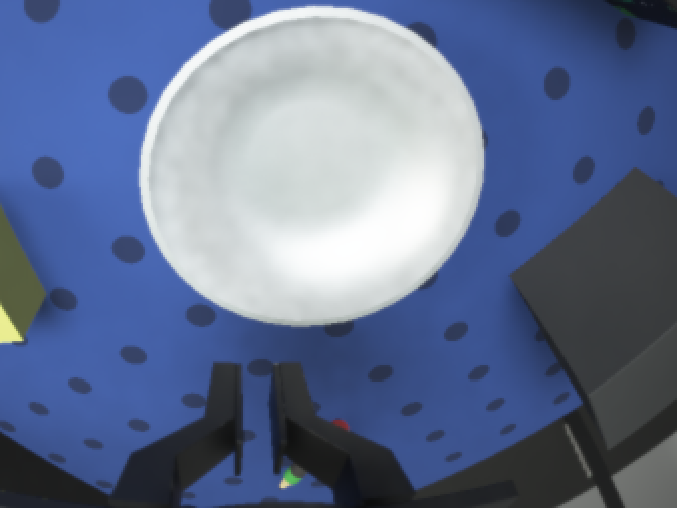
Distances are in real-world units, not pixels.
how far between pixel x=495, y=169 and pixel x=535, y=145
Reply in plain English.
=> The 3D distance between pixel x=495, y=169 and pixel x=535, y=145 comes to 0.9 inches.
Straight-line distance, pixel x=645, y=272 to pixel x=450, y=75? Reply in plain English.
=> Pixel x=645, y=272 and pixel x=450, y=75 are 5.3 inches apart.
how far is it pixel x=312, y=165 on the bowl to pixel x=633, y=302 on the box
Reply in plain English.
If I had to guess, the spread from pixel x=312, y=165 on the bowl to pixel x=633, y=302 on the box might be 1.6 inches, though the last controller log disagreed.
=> The vector from pixel x=312, y=165 on the bowl to pixel x=633, y=302 on the box has a length of 6.3 inches.
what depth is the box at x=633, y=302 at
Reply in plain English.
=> In camera coordinates, the box at x=633, y=302 has a depth of 6.9 inches.
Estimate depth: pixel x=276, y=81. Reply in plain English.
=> The range from the camera to pixel x=276, y=81 is 6 inches.
